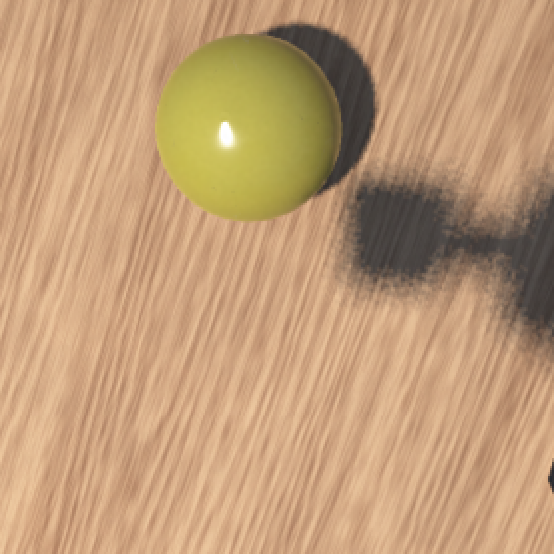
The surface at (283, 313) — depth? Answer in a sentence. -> Its depth is about 30.3 centimetres.
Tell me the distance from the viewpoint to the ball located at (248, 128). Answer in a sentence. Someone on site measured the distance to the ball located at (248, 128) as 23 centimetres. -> It's 23 centimetres away.
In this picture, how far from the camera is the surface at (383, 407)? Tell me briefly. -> 29.3 centimetres from the camera.
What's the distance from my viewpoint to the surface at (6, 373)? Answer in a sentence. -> The depth is 32.4 centimetres.
